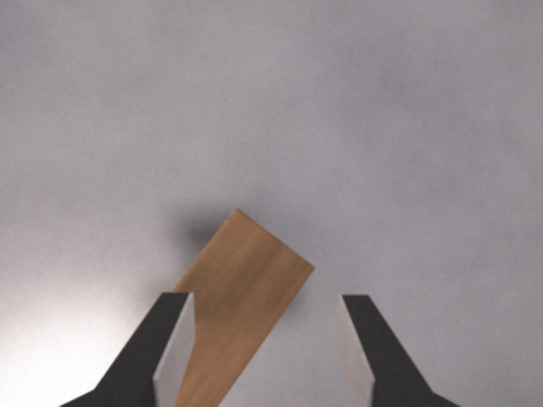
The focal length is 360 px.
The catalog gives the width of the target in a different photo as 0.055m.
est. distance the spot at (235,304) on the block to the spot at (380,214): 0.068m
